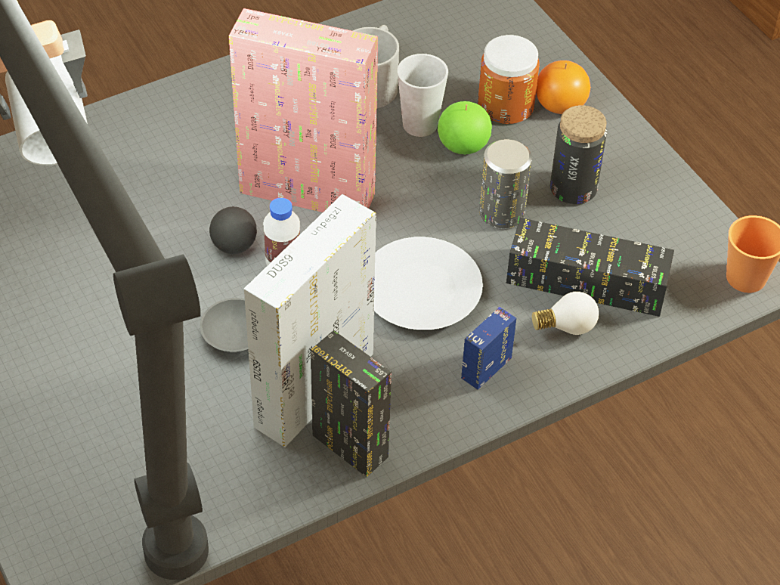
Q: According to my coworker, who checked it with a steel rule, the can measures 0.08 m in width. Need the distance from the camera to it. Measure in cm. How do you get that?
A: Actual span ≈ 8.0 cm (your figure)
Opposite edges: (481, 182), (527, 186)
Span in pixels = √((527 − 481)² + (186 − 182)²) = 46 px
Focal length ≈ 1650 px
Depth = focal length × actual span / span in pixels = 1650 × 8.0 / 46 = 287.0 cm
